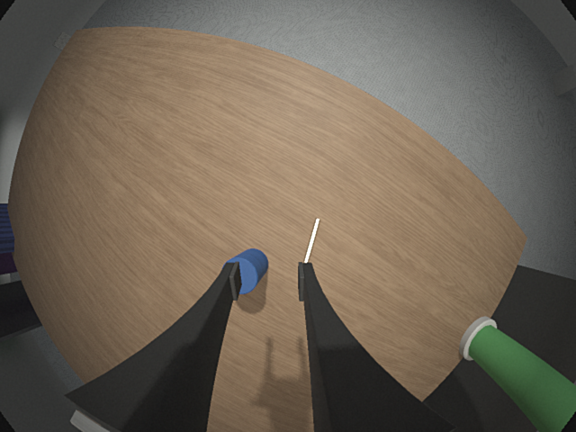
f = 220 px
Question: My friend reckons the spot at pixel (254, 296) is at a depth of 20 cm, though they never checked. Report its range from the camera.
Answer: 29.6 cm.

